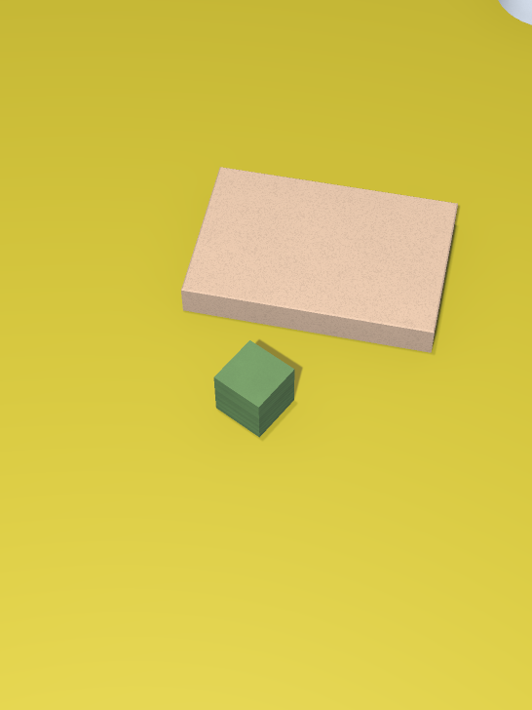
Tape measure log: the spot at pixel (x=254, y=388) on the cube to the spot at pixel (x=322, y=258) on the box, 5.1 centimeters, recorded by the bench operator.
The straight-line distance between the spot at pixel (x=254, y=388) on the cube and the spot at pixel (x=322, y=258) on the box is 5.1 centimeters.
